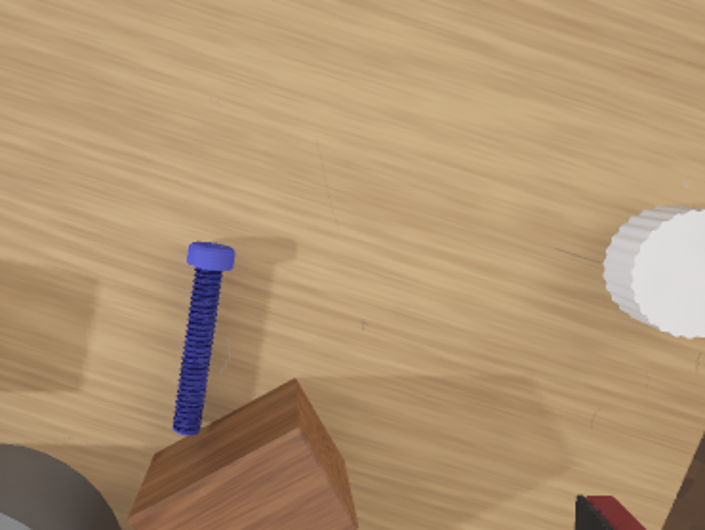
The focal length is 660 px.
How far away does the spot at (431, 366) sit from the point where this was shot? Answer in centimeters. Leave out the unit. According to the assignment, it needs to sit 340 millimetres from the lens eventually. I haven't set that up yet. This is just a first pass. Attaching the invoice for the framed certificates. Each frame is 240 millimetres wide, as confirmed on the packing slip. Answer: 28.3
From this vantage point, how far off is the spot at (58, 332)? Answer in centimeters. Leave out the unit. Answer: 26.3
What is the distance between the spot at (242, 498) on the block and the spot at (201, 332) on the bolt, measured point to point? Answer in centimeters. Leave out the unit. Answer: 6.5
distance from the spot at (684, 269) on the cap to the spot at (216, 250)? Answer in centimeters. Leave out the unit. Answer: 17.3
